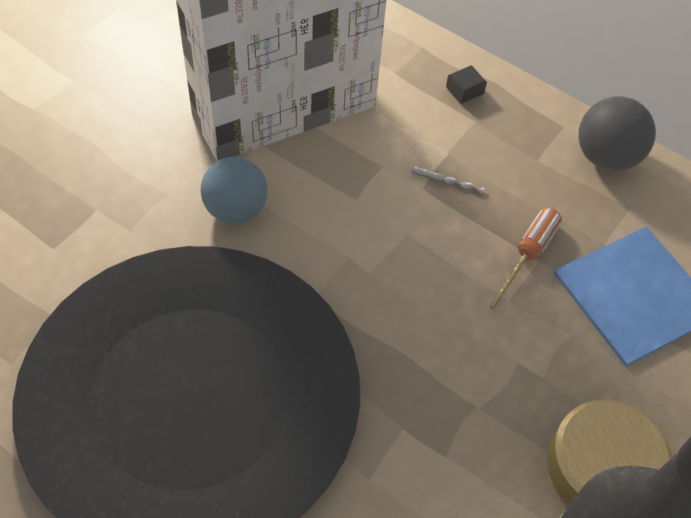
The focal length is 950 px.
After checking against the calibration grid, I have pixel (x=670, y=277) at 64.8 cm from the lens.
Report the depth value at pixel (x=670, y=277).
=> 64.8 cm
